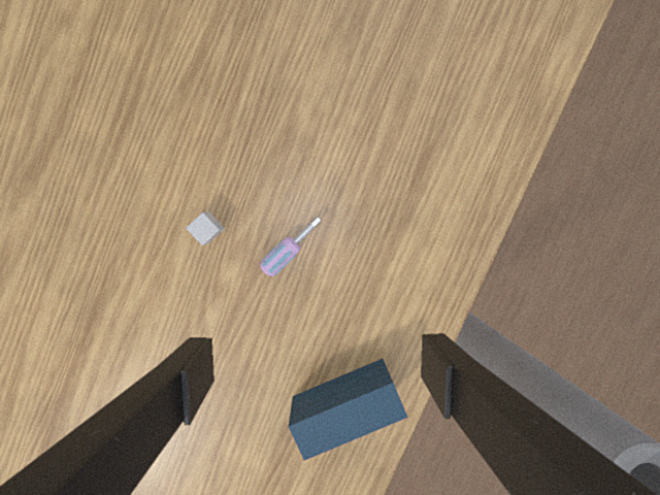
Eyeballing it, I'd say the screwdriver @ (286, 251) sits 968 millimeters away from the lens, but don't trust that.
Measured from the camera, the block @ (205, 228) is 387 millimeters away.
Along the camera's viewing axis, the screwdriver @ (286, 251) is 395 millimeters out.
